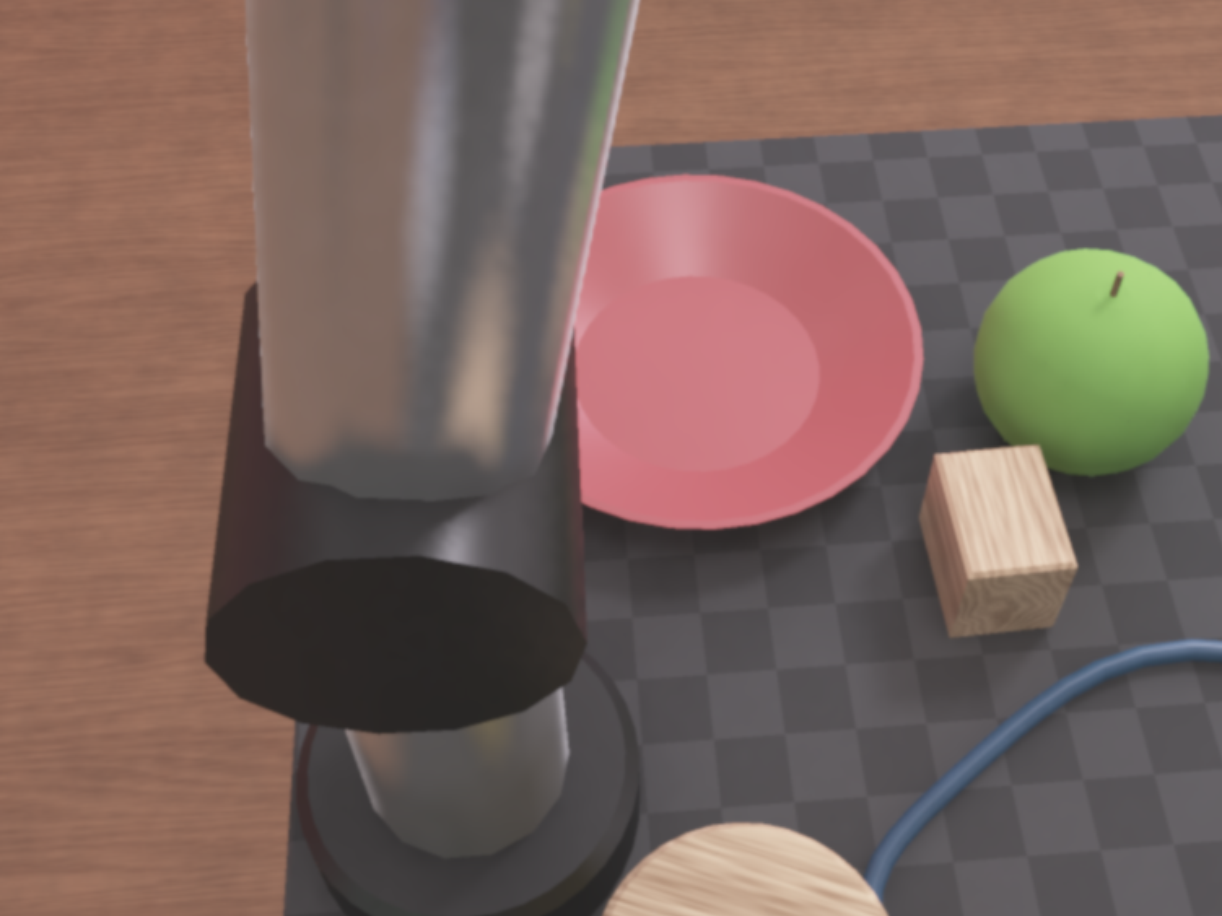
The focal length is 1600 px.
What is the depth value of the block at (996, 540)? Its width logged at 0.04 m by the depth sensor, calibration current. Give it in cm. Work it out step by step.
Actual span: about 4.0 cm (your figure)
Edges: (929, 556), (1063, 523)
Apparent span = sqrt((1063 - 929)^2 + (556 - 523)^2) = 138 px
Distance from the camera = focal length * actual span / apparent span = 1600 * 4.0 / 138 = 46.4 cm
